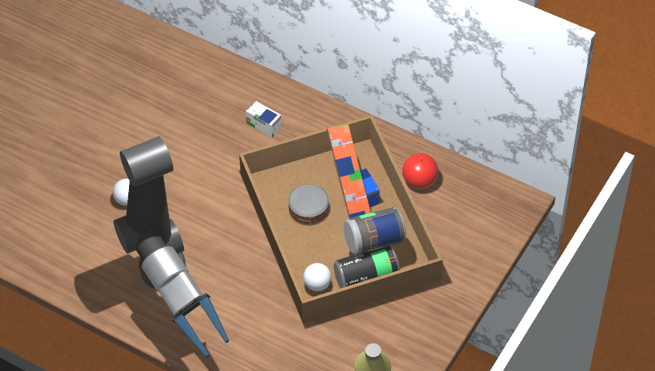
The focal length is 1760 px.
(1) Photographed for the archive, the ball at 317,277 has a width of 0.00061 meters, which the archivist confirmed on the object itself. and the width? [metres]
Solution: Roughly 0.05 meters. The 0.00061 meters figure must have the wrong number or unit.
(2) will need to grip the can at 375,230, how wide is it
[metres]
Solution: 0.07 meters
